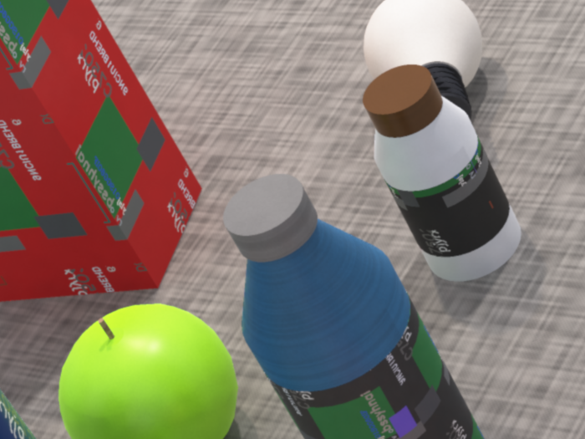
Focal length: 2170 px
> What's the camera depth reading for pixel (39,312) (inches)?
40.3
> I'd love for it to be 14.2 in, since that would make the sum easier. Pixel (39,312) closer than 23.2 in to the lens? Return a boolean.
false
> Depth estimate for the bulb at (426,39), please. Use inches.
38.4
